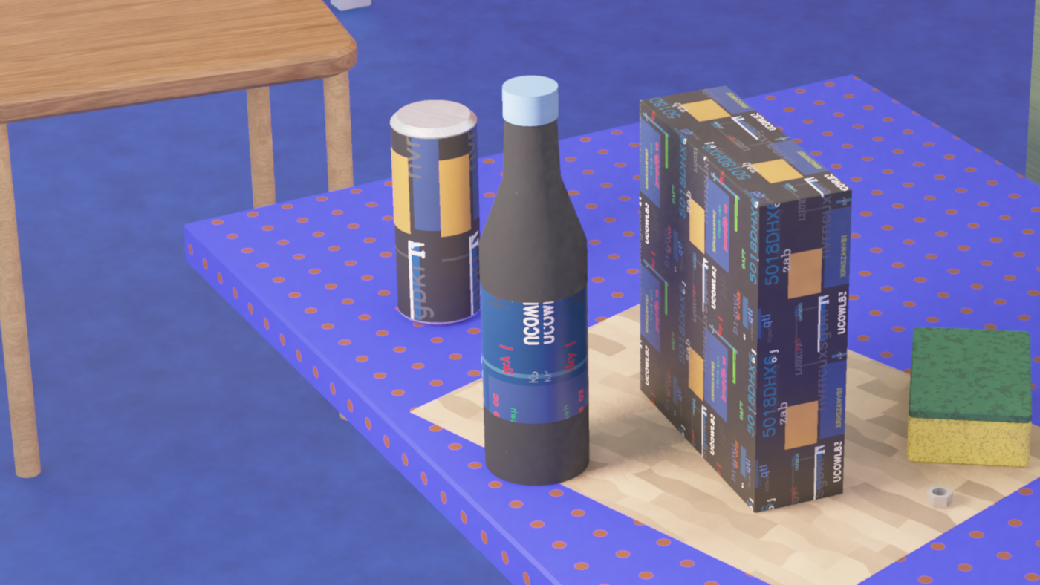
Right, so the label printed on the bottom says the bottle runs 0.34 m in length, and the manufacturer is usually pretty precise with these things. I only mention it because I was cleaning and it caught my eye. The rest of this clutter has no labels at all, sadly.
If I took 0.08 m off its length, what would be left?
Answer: Going by the figure you gave, it's 0.26 m.
